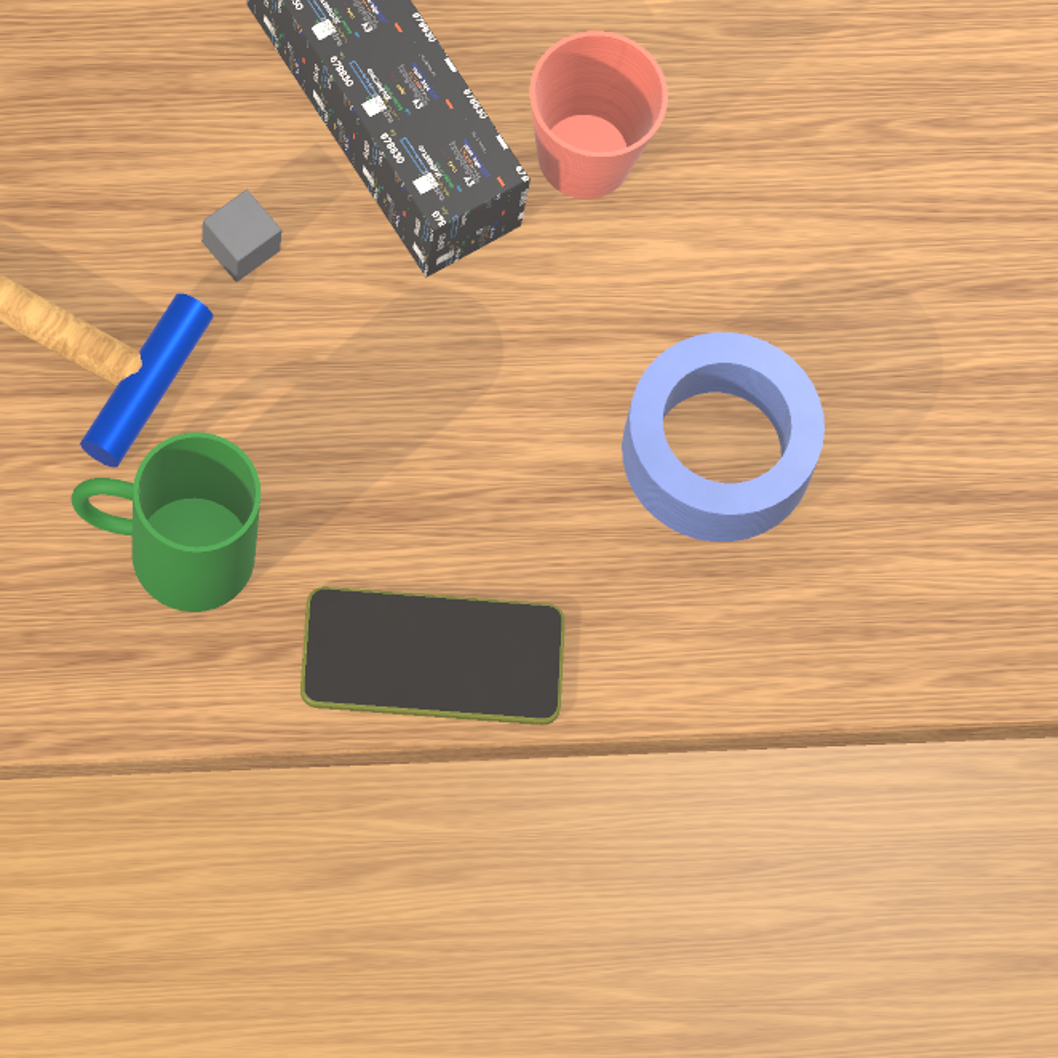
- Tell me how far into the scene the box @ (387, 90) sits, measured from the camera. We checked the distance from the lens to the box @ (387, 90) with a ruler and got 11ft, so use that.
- 11ft
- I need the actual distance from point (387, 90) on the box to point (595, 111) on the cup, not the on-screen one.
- about 0.5ft
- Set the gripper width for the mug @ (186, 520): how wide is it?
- about 0.3ft
